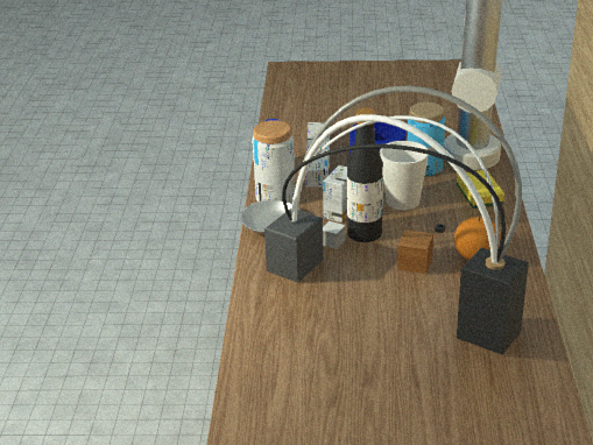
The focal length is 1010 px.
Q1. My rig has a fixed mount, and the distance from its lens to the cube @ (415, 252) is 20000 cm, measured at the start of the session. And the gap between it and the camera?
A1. Roughly 162 cm. The 20000 cm figure must have the wrong number or unit.

